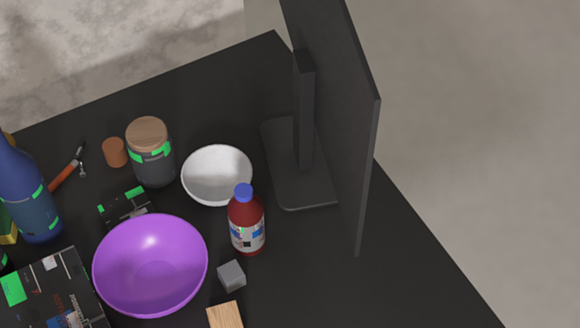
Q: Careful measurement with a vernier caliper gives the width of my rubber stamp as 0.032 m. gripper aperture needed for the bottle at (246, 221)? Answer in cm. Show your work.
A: Depth ≈ 123.0 cm
Endpoints: (228, 220), (263, 218)
Size in the image = sqrt((263 - 228)^2 + (220 - 218)^2) = 35 px
Focal length ≈ 740 px
Real size = depth * size in the image / focal length = 123.0 * 35 / 740 = 5.8 cm
